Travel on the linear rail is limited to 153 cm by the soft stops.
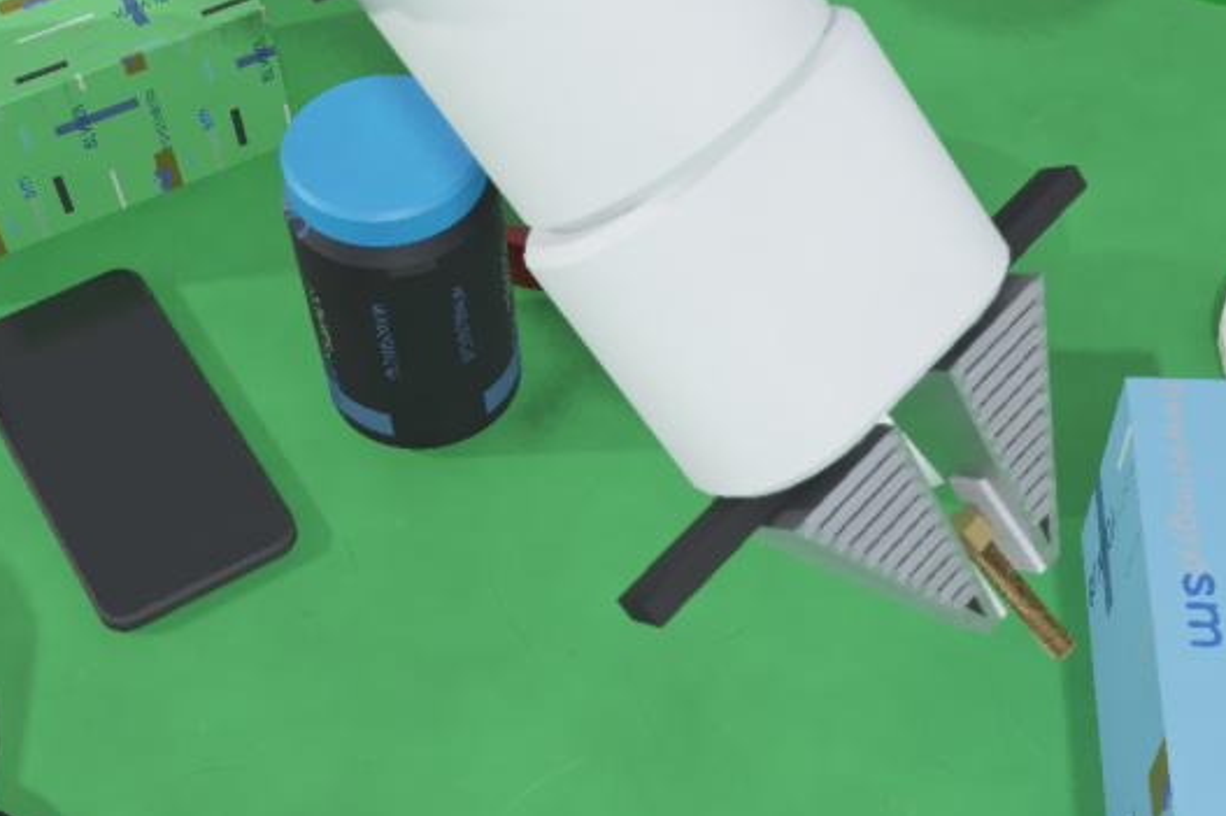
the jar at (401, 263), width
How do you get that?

Distance ≈ 63.1 cm
Opposite edges: (303, 287), (506, 236)
Size in pixels = √((506 − 303)² + (287 − 236)²) = 209 px
Focal length ≈ 1970 px
Actual size = distance × size in pixels ÷ focal length = 63.1 × 209 ÷ 1970 = 6.7 cm
